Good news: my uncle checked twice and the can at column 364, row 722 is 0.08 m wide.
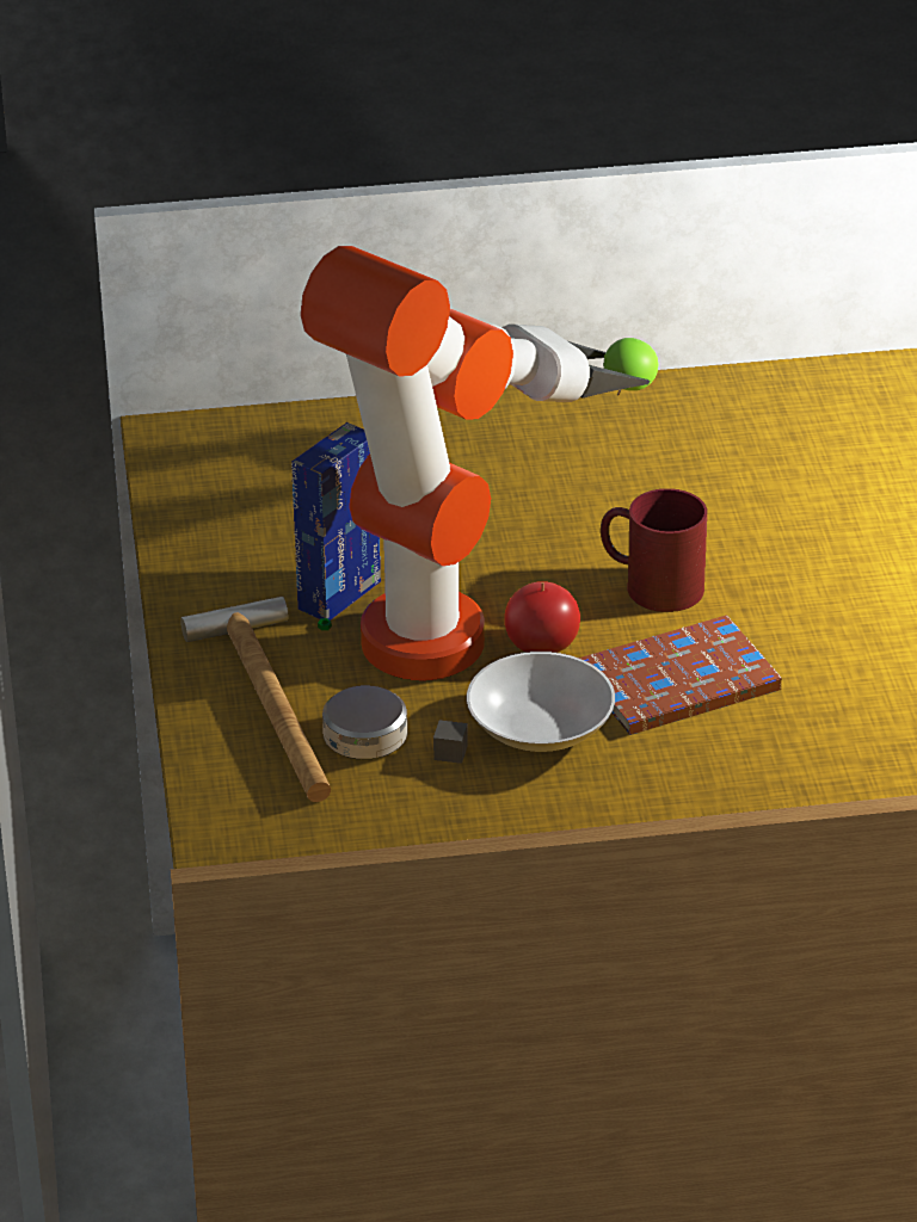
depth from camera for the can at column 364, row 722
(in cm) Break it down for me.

True size ≈ 8.0 cm (from the question)
Opposite edges: (322, 723), (406, 723)
Size in the image = 406 − 322 = 84 px
Focal length ≈ 3570 px
Distance from the camera = focal length × true size / size in the image = 3570 × 8.0 / 84 = 340.0 cm
